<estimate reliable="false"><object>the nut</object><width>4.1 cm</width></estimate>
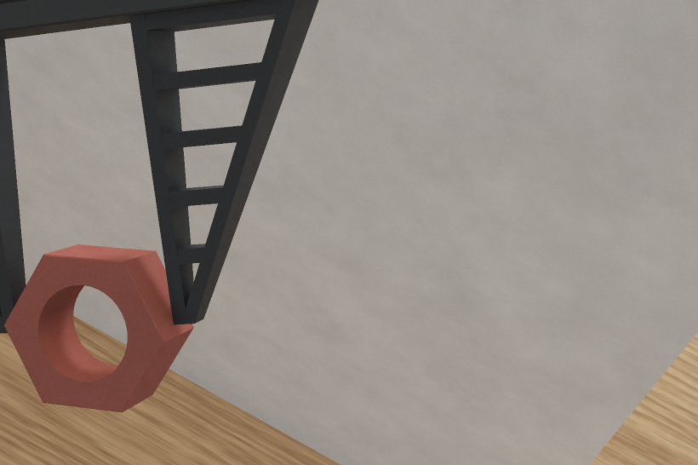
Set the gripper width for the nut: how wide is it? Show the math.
Distance from the camera: about 29.5 cm
Endpoints: (23, 362), (167, 291)
Span in pixels = sqrt((167 - 23)^2 + (362 - 291)^2) = 161 px
Focal length: about 1390 px
Physical span = distance from the camera * span in pixels / focal length = 29.5 * 161 / 1390 = 3.4 cm
